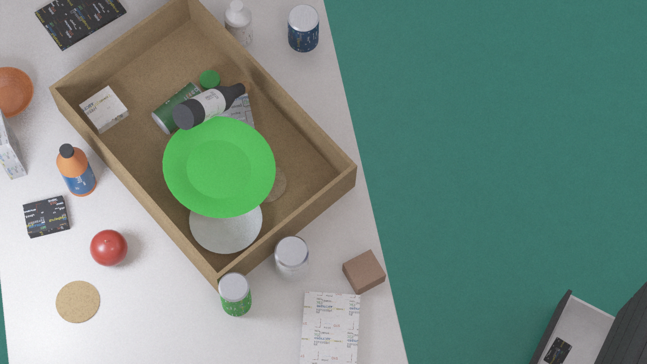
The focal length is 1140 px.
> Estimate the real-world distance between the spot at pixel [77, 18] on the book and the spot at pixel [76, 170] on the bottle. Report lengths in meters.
About 0.48 meters
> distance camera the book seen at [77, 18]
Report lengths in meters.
About 2.77 meters
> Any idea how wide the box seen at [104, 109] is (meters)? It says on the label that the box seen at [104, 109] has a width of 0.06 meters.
0.06 meters
